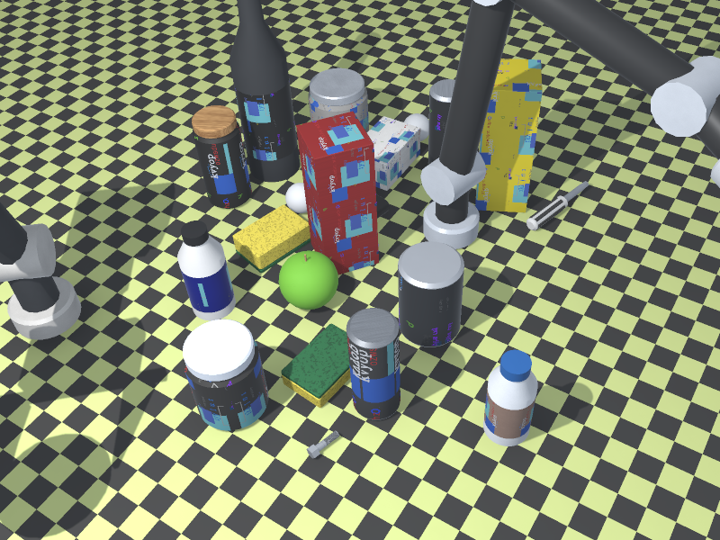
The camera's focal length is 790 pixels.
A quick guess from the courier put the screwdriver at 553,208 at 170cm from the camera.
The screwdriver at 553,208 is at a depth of 106.6cm.
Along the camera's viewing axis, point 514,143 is 100.9cm out.
